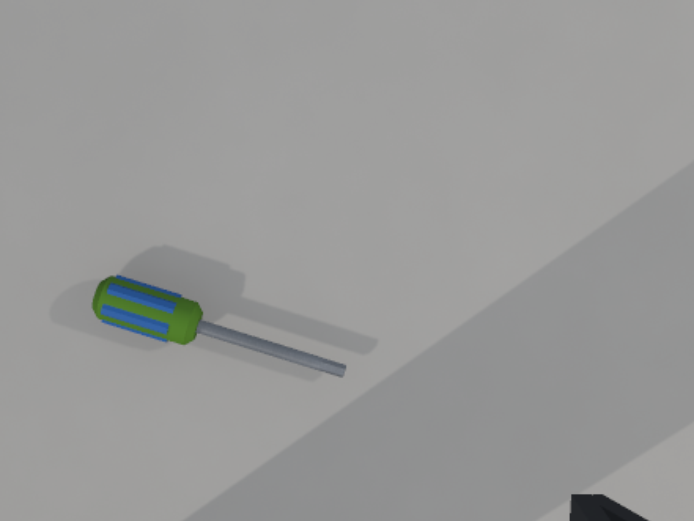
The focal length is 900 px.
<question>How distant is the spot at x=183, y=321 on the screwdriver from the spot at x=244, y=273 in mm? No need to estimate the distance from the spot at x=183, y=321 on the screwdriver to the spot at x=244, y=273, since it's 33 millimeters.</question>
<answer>33</answer>
